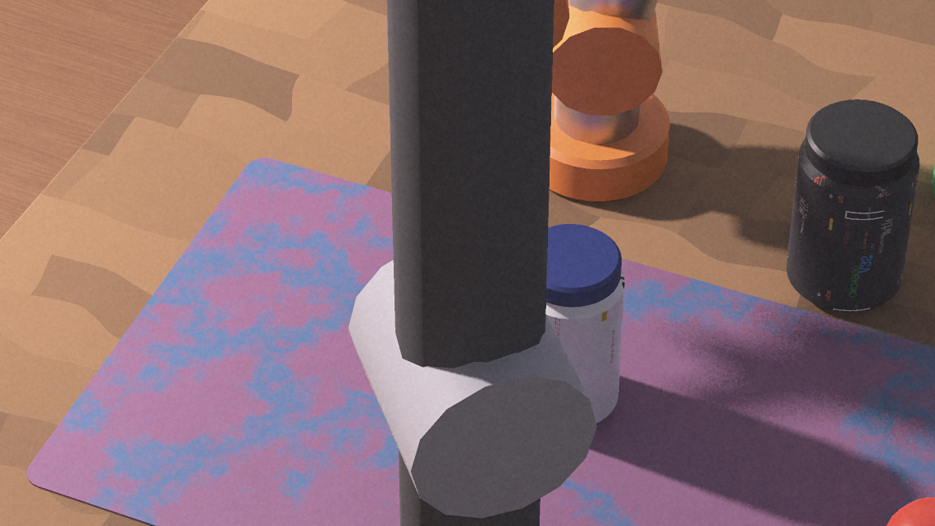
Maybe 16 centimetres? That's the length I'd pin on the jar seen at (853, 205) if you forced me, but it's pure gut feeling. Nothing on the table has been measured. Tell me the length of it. approximately 13 centimetres
